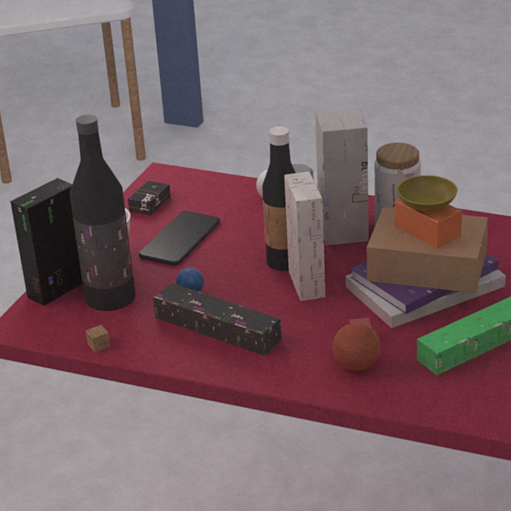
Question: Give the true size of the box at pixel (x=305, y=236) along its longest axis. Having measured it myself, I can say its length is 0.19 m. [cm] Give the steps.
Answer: Real size = 19.0 cm (as stated)
So the length is 19.0 cm.
